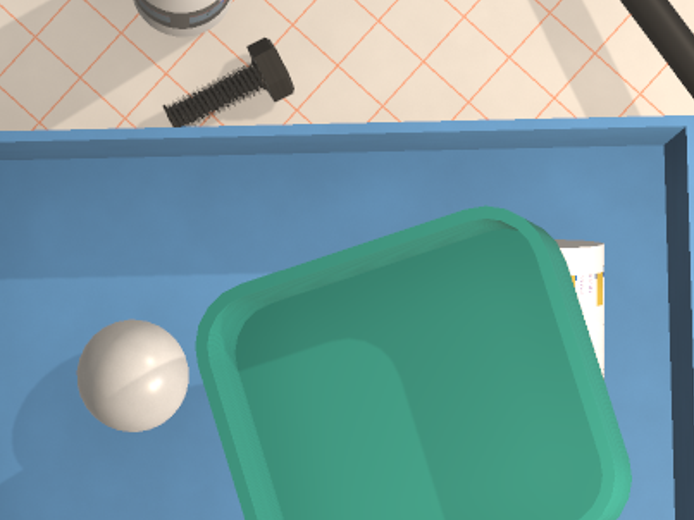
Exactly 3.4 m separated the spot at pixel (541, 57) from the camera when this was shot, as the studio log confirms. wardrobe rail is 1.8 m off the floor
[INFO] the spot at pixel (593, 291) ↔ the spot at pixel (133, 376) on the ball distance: 0.4 m
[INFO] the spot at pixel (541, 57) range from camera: 3.4 m
